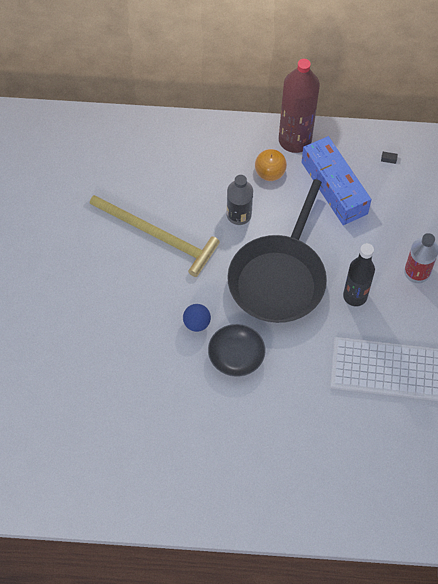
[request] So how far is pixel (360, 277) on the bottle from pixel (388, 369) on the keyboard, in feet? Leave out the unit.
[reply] 0.8
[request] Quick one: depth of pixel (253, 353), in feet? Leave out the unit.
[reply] 8.8
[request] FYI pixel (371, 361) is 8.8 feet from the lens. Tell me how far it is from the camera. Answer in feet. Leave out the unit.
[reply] 8.8
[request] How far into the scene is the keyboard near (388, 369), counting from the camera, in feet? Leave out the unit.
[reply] 8.8
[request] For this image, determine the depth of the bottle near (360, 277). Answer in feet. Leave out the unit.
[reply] 8.7
